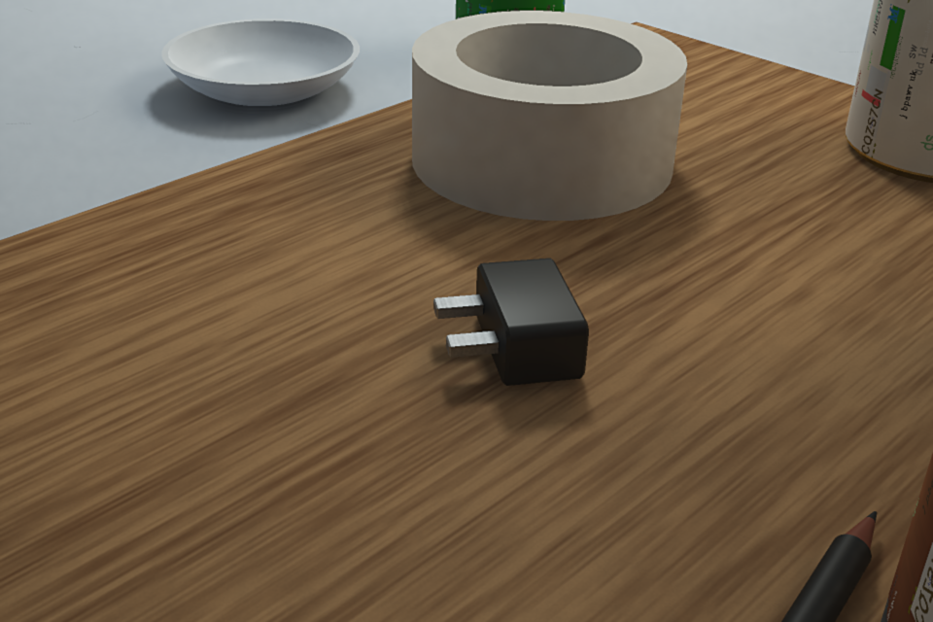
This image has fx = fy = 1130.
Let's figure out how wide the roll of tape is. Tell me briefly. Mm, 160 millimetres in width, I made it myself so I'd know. Edge to edge, the roll of tape spans 160 millimetres.
